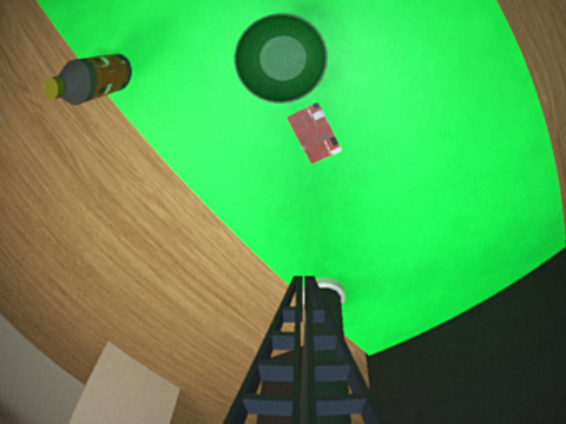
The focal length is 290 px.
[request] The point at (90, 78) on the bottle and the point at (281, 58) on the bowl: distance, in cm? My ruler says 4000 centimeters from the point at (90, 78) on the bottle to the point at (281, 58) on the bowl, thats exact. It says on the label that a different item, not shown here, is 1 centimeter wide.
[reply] About 27 centimeters, going by the photo. Is 4000 centimeters a typo?
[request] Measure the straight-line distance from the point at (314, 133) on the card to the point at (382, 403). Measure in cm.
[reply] ~62.9 centimeters.
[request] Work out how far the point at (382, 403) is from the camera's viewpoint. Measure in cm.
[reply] ~57.7 centimeters.
